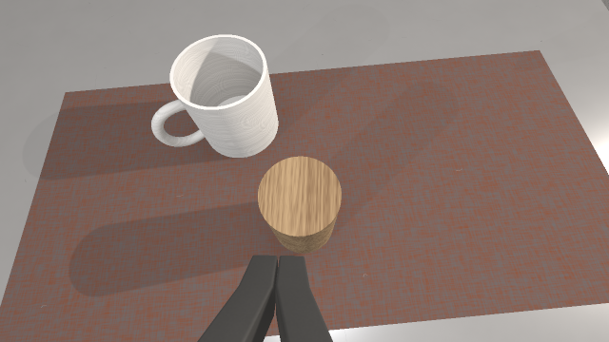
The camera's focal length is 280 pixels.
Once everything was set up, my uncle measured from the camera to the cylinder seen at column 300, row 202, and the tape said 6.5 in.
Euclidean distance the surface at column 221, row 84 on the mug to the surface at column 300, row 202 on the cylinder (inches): 6.2
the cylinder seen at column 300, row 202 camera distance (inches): 6.5
